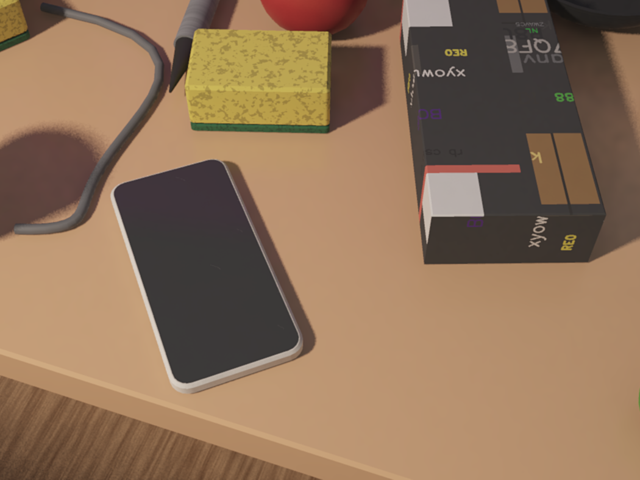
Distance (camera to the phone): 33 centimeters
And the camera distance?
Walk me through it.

Depth ≈ 33.0 cm (given)
No estimate is needed, so the answer is 33.0 cm.
